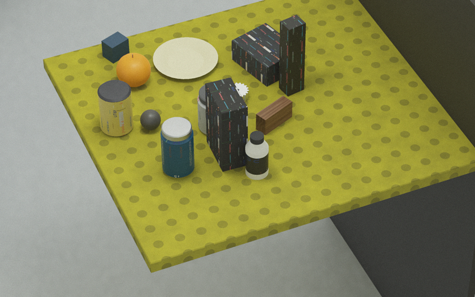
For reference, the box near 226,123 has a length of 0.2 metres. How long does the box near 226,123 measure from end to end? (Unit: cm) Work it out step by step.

Real size = 20.0 cm (given)
Answer: 20.0 cm
